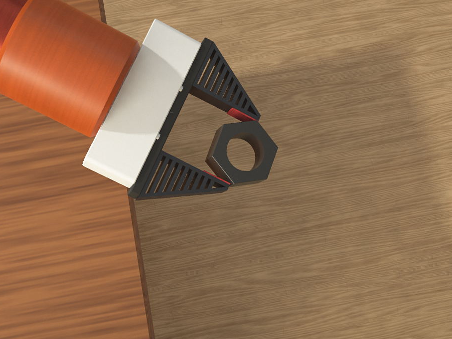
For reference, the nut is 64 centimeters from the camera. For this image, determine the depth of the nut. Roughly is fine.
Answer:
64 centimeters
